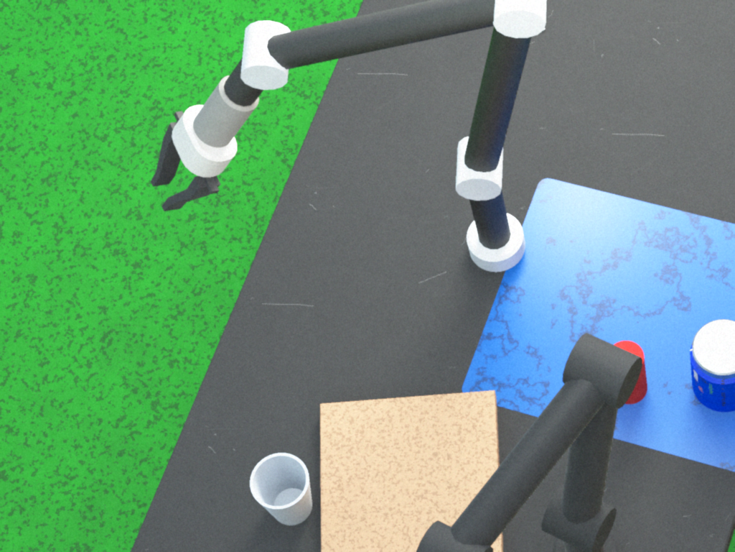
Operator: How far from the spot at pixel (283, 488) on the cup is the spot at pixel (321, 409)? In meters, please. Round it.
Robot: My estimate is 0.1 metres.
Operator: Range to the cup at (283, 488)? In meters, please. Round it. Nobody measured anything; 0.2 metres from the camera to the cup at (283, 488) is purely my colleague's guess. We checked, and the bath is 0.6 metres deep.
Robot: I'd estimate 2.7 metres.
